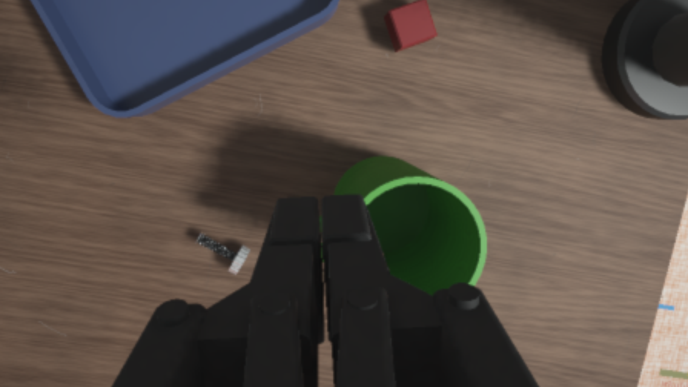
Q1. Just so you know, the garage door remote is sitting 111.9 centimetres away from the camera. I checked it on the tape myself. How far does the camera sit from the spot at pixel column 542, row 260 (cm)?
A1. 35.1 centimetres

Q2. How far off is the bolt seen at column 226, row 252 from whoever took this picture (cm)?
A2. 32.2 centimetres

